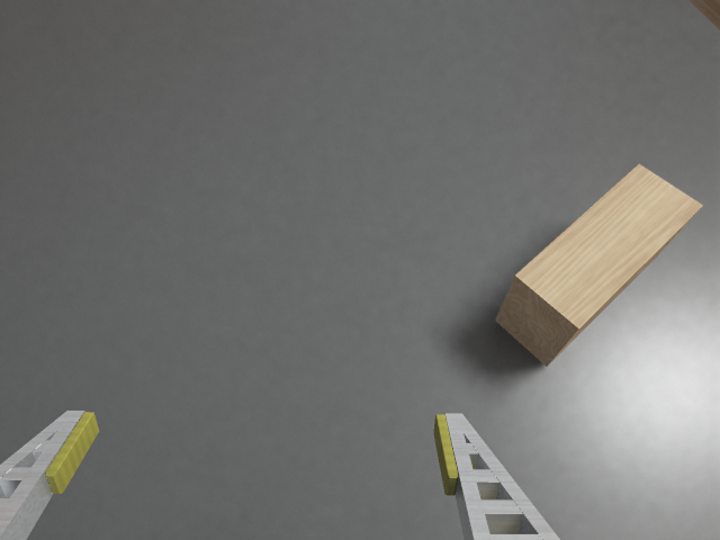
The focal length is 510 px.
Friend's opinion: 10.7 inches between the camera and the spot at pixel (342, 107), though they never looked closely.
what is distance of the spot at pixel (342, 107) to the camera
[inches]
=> 13.7 inches
